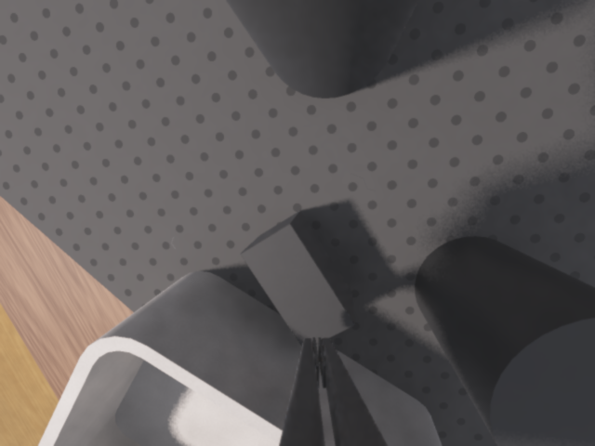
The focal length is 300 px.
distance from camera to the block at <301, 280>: 13.1 centimetres
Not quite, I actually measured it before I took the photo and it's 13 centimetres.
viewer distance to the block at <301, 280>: 13 centimetres
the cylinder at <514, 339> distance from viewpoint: 8.1 centimetres
